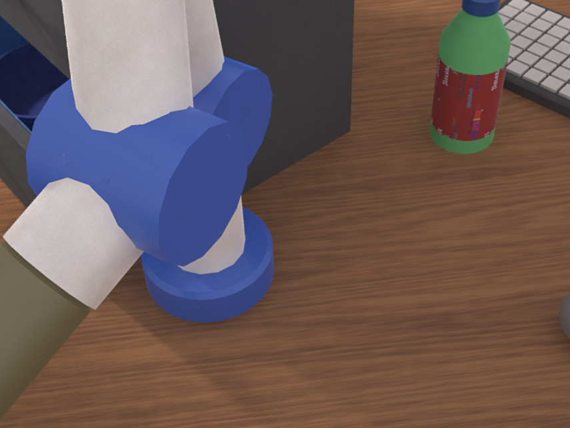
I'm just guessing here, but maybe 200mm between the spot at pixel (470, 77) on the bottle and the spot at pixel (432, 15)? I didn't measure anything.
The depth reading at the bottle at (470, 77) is 725mm.
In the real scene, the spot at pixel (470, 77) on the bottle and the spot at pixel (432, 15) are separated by 234mm, point to point.
